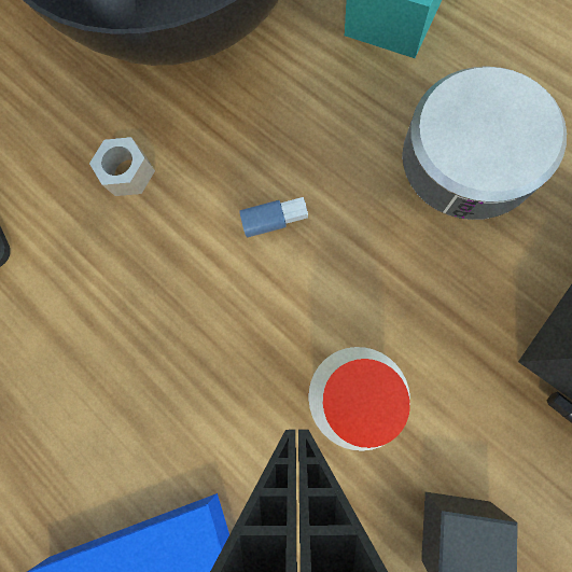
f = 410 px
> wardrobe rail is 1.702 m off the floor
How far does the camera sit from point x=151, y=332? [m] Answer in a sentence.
Its depth is about 0.255 m.
